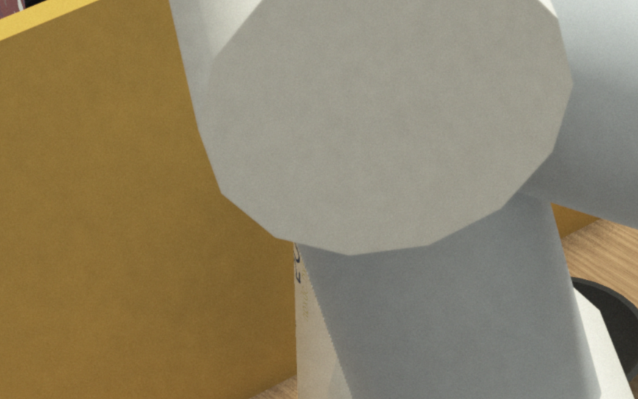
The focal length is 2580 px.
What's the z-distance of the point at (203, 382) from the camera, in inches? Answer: 40.8
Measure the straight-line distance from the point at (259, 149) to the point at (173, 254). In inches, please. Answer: 13.1
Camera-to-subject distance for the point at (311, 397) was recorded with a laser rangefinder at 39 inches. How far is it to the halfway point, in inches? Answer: 19.5
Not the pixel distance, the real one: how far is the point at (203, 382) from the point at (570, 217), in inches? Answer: 7.8
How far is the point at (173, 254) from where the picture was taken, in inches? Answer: 39.1
